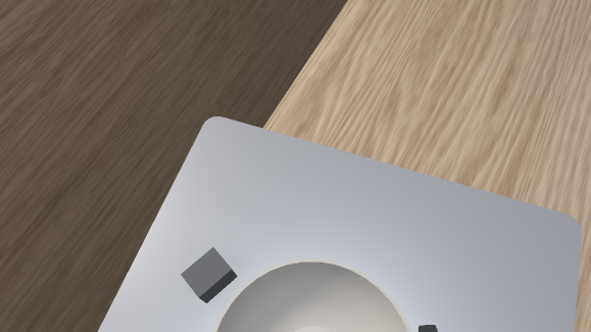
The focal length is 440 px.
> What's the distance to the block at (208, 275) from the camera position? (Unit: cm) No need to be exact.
41 centimeters.
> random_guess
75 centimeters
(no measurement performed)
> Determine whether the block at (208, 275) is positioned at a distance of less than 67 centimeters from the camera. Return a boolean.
True
